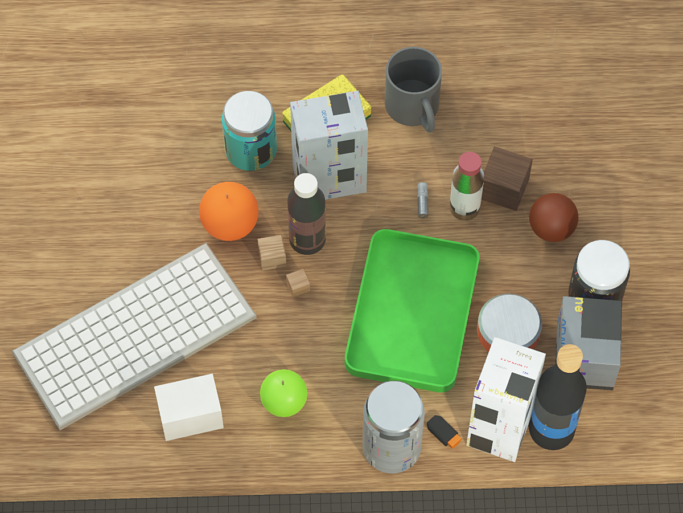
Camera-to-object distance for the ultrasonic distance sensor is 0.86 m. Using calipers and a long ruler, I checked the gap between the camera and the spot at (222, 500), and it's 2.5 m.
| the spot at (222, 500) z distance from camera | 2.5 m |
